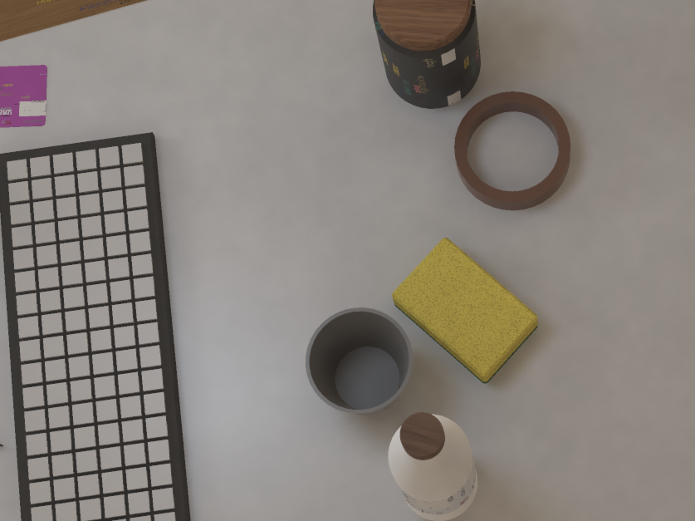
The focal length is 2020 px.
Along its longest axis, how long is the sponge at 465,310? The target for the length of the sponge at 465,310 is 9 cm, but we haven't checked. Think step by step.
Distance ≈ 159.4 cm
Edge pixels: (416, 266), (514, 353)
Apparent size = √((514 − 416)² + (353 − 266)²) = 131 px
Actual size = distance × apparent size ÷ focal length = 159.4 × 131 ÷ 2020 = 10.3 cm
